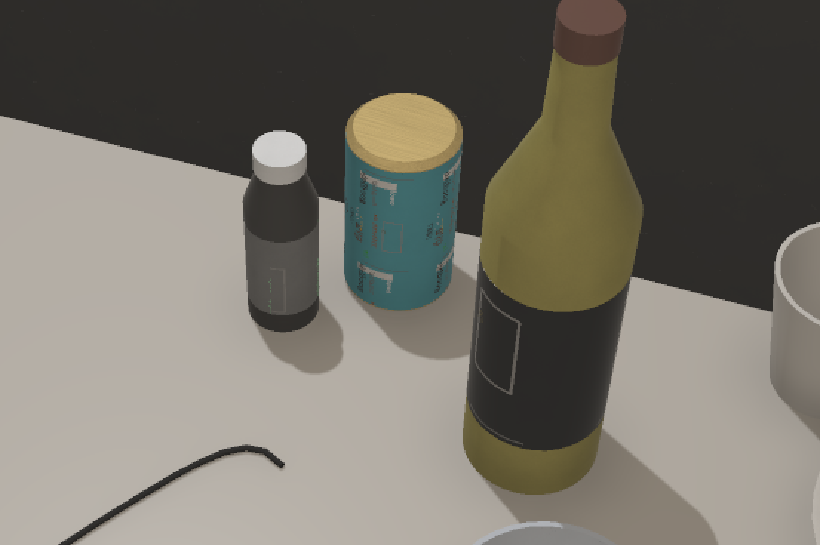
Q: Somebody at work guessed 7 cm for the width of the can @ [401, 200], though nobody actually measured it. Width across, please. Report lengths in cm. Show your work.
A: Depth ≈ 97.1 cm
Edges: (346, 201), (457, 203)
Apparent size = √((457 - 346)² + (203 - 201)²) = 111 px
Focal length ≈ 1700 px
Physical size = depth × apparent size / focal length = 97.1 × 111 / 1700 = 6.3 cm
